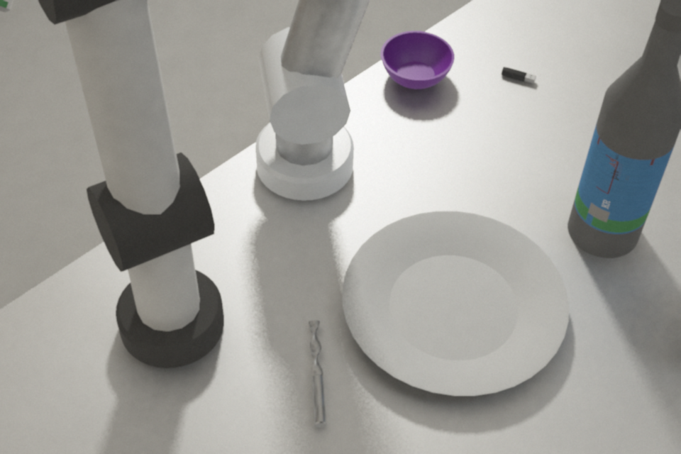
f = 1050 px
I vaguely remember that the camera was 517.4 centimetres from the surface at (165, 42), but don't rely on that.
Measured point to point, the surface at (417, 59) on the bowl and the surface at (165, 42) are 119.9 centimetres apart.
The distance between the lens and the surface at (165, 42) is 235.4 centimetres.
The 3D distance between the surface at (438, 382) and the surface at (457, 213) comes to 20.7 centimetres.
